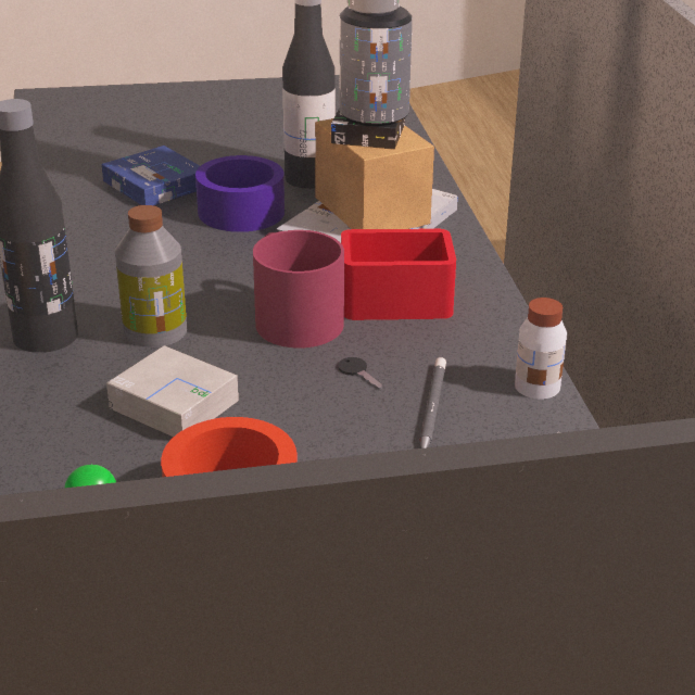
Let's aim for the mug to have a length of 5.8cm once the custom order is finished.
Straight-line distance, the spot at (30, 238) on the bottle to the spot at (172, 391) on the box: 18.9cm.
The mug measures 8.3cm across.
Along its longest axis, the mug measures 11.8cm.
